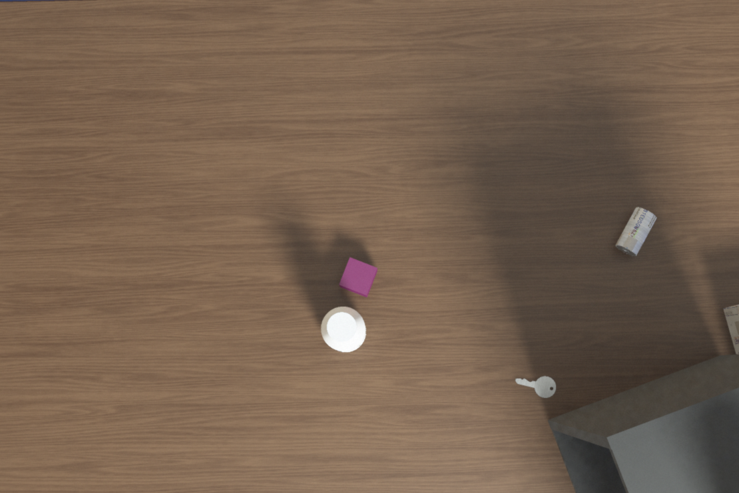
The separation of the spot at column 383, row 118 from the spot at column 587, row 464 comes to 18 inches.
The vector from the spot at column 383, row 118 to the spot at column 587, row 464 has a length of 18 inches.
